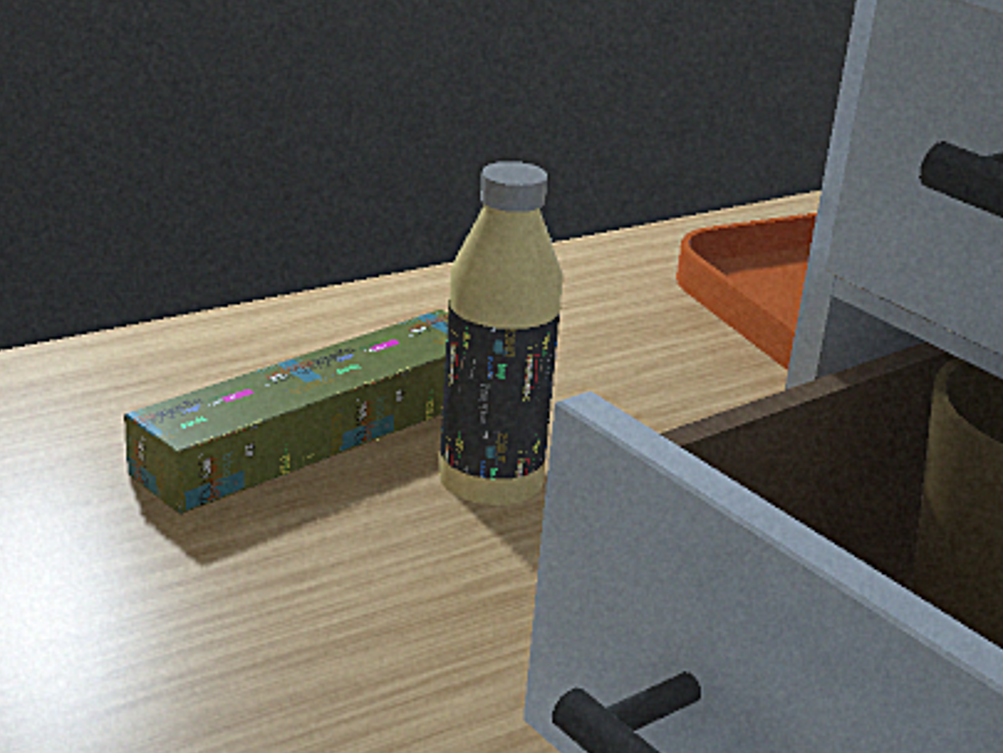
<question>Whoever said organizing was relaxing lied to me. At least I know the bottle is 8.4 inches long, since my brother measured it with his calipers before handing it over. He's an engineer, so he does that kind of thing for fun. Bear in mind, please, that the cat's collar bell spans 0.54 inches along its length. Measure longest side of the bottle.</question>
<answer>8.4 inches.</answer>
